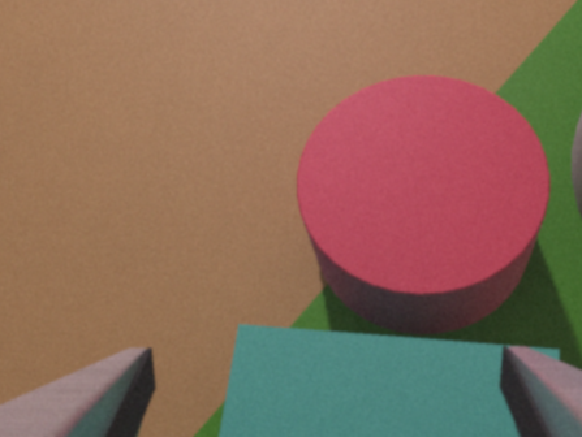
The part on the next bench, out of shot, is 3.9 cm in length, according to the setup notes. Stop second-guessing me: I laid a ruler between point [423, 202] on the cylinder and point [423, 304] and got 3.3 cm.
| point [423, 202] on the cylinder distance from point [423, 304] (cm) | 3.3 |
